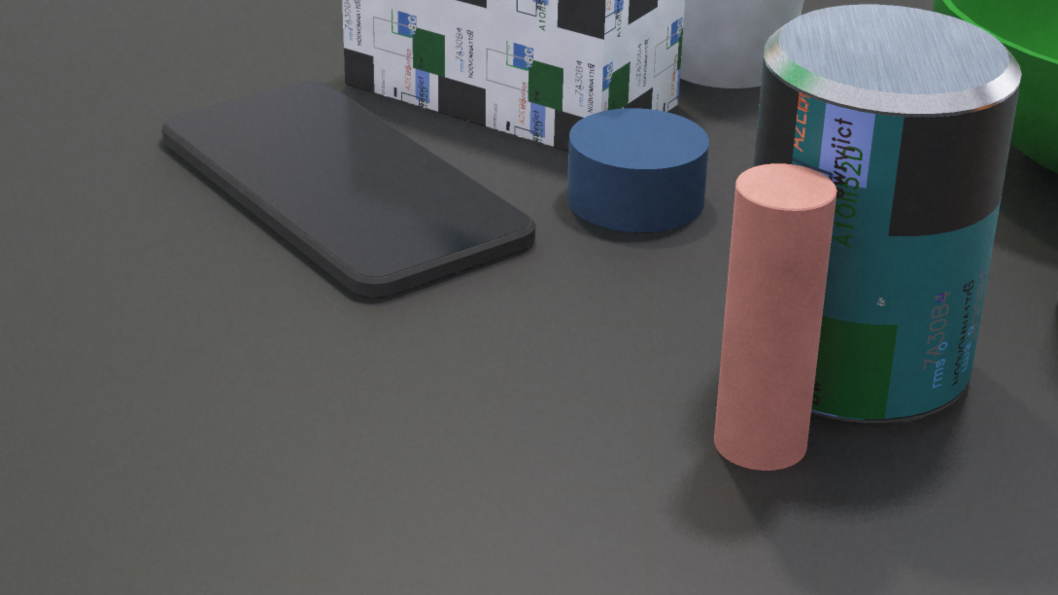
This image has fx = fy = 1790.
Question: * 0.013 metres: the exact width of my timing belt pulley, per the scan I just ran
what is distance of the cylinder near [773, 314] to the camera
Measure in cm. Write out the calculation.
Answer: True size: about 2.7 cm
Opposite edges: (725, 312), (821, 321)
Size in the image = sqrt((821 - 725)^2 + (321 - 312)^2) = 96 px
Depth = focal length * true size / size in the image = 1790 * 2.7 / 96 = 50.3 cm
